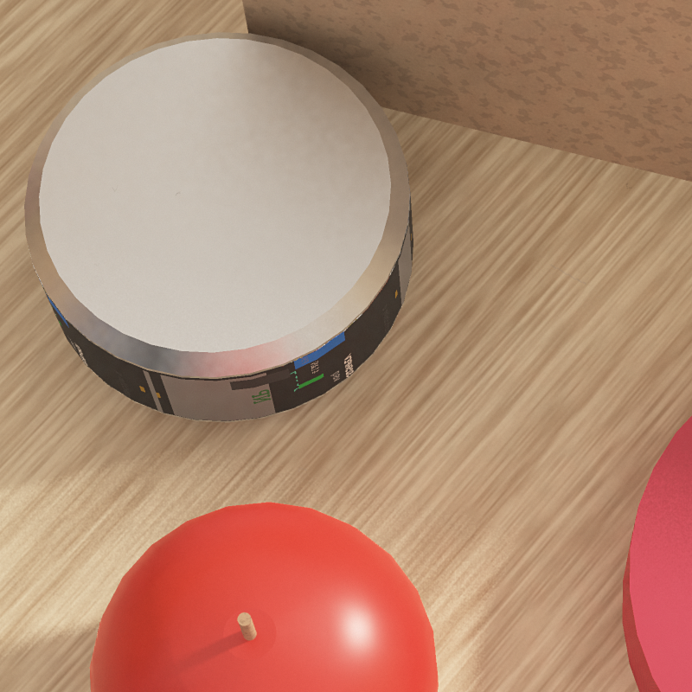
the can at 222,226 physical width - 8.3 cm
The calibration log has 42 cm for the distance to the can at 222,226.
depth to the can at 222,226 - 42 cm
